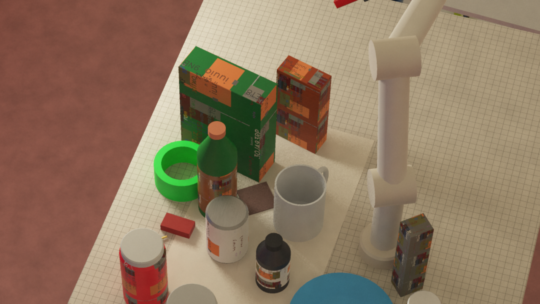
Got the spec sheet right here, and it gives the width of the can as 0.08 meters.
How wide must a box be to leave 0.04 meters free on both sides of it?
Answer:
0.16 meters
